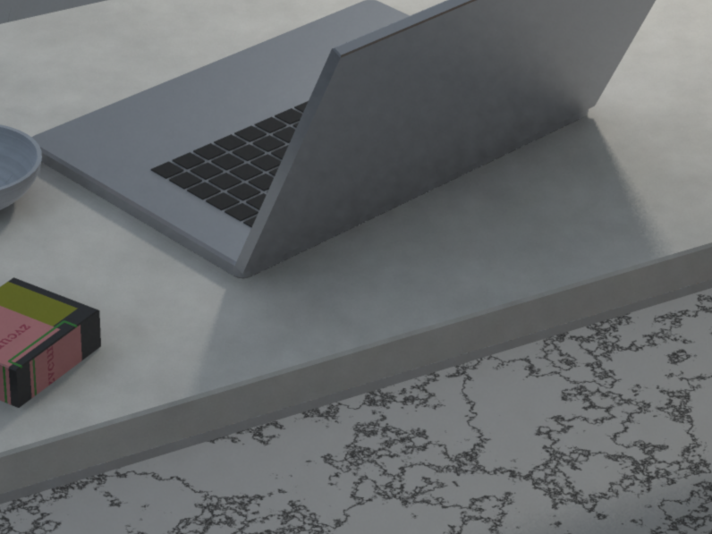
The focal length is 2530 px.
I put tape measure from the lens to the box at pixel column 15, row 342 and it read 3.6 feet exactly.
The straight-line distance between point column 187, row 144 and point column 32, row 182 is 0.3 feet.
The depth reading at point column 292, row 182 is 3.7 feet.
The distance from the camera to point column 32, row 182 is 4 feet.
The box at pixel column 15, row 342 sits 3.6 feet from the camera.
